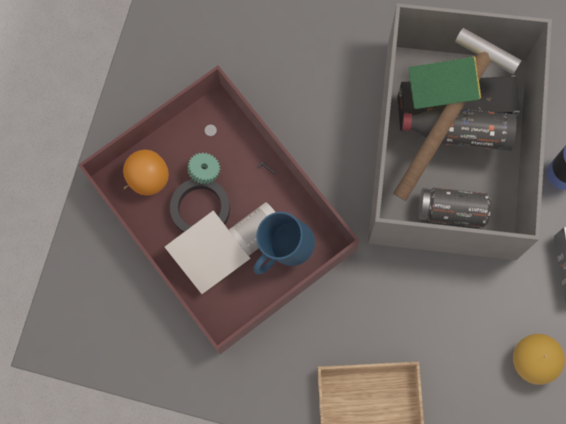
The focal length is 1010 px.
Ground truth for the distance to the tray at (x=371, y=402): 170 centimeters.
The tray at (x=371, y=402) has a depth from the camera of 170 centimeters.
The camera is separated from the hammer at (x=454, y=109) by 166 centimeters.
